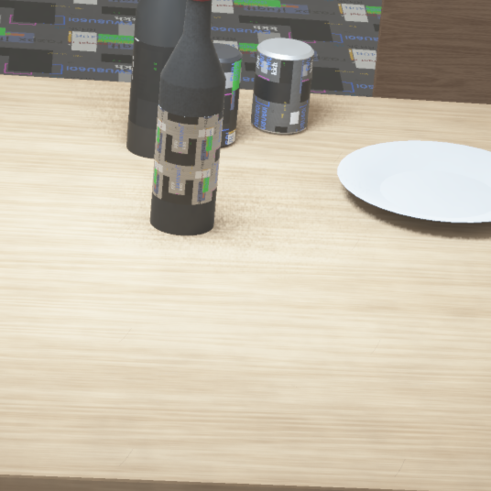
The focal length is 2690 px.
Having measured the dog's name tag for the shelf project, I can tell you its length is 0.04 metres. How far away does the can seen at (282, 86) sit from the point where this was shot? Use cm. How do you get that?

Physical size ≈ 12.4 cm
Endpoints: (278, 133), (286, 38)
Apparent size = √((286 - 278)² + (133 - 38)²) = 95 px
Depth = focal length · physical size / apparent size = 2690 · 12.4 / 95 = 351.1 cm
